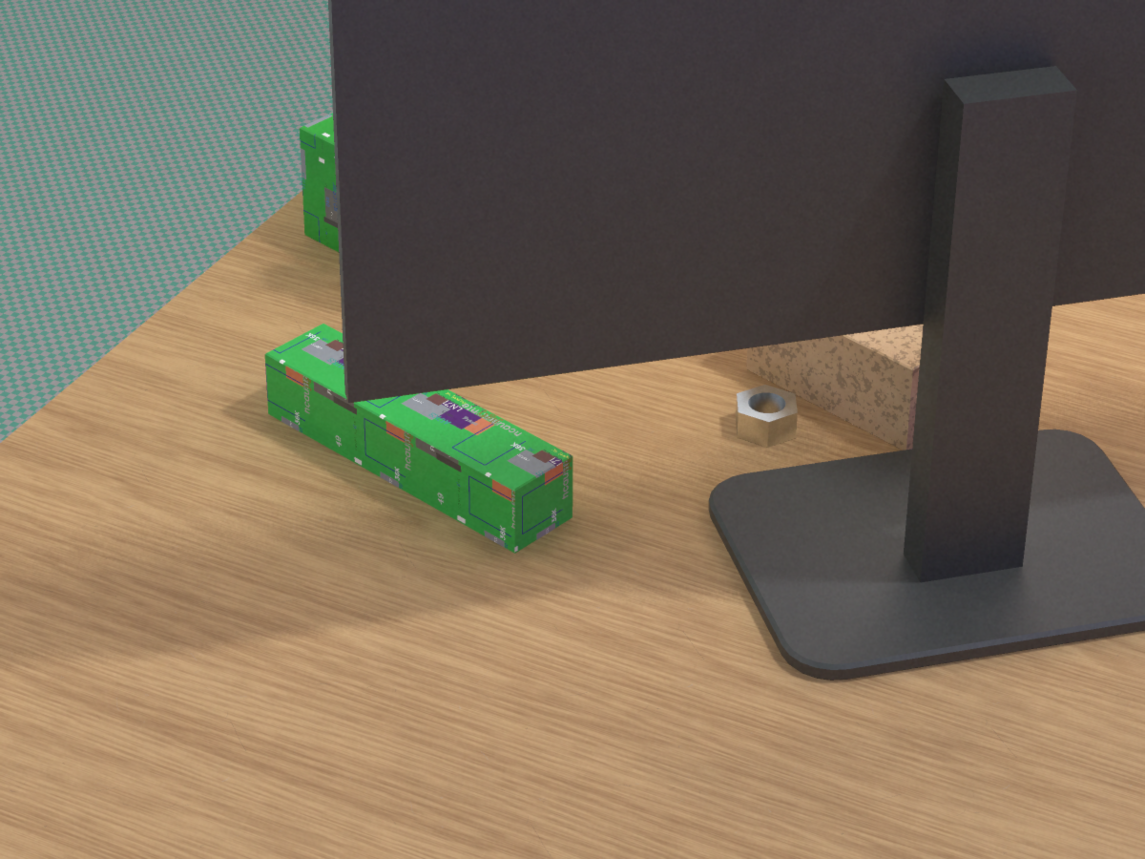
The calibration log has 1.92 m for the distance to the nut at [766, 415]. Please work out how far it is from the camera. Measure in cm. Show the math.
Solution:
Distance ≈ 192.0 cm (given)
So the depth is 192.0 cm.
